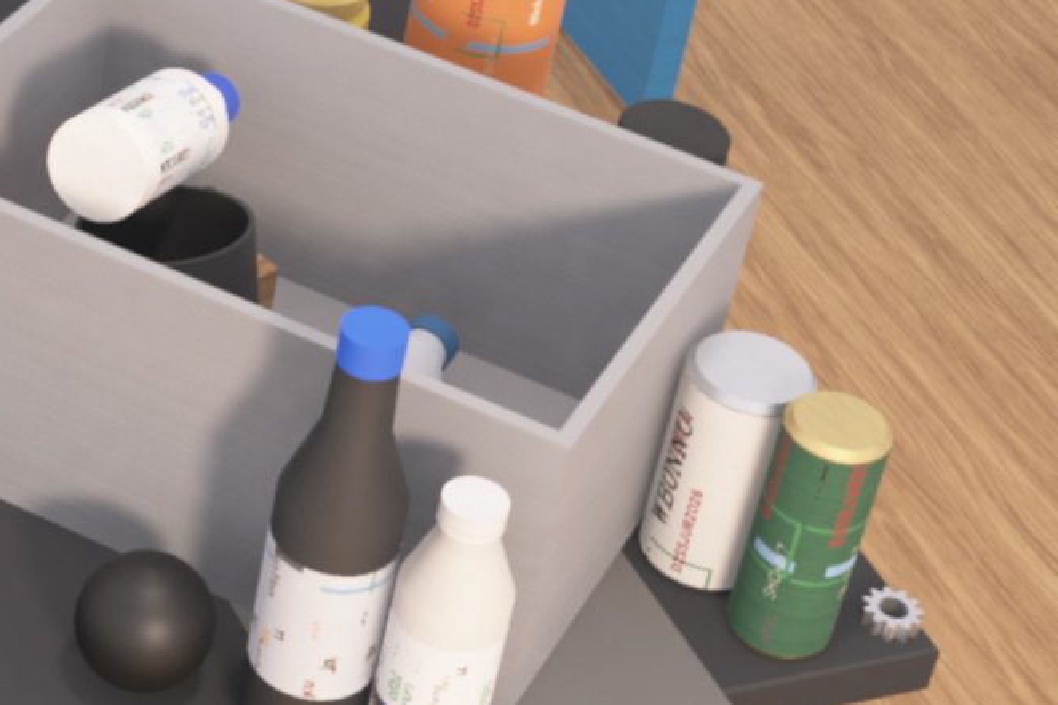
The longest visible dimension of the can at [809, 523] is 0.14 m.
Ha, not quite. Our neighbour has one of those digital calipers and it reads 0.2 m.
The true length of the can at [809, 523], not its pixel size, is 0.2 m.
